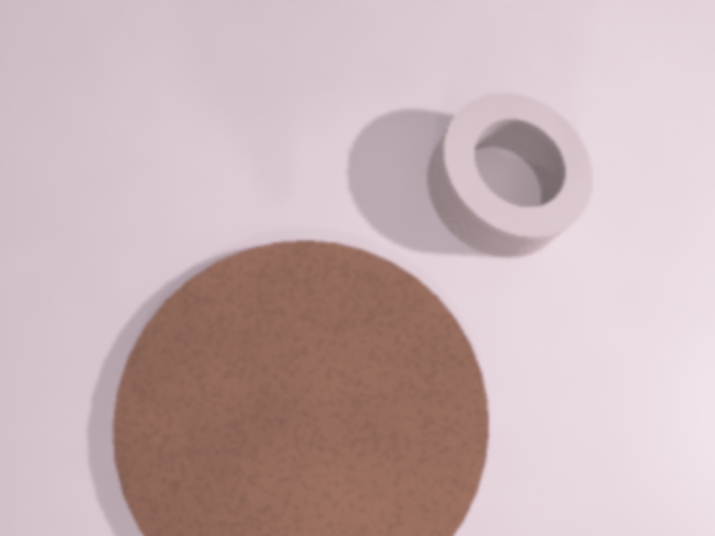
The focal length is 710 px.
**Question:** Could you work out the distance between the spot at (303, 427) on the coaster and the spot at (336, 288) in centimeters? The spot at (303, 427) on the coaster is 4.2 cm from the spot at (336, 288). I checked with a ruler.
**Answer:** 4.2 centimeters

